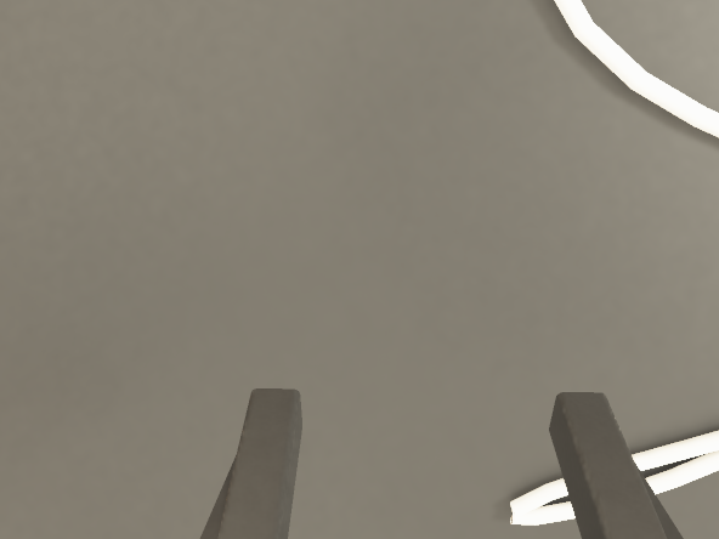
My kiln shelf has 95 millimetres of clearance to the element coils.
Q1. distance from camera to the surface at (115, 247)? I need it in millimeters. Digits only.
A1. 247

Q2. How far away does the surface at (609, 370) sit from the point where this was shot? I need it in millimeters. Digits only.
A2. 220

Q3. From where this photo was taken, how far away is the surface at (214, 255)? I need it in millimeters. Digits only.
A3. 239

